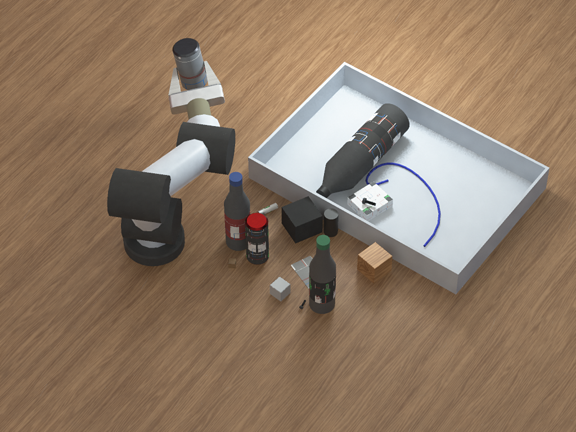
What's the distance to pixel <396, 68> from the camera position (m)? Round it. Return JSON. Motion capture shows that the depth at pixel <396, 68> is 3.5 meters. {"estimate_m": 3.5}
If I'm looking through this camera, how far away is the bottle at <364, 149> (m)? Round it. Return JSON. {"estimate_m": 3.3}
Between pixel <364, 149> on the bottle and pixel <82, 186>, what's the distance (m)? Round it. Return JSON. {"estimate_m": 0.6}
